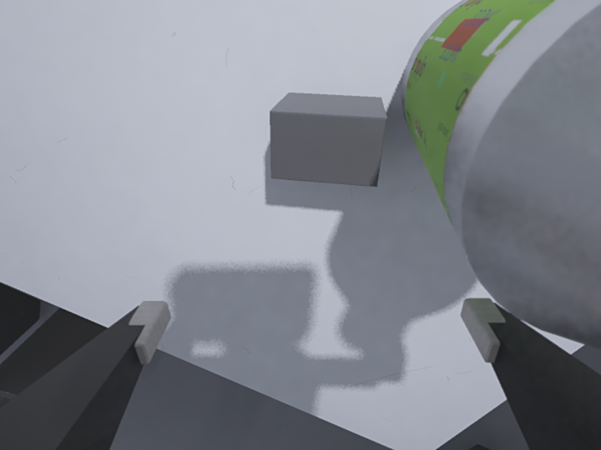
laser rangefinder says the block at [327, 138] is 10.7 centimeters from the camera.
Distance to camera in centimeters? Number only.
10.7
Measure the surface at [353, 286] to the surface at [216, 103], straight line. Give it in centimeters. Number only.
10.6
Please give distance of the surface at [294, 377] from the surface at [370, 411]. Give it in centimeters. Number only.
5.4
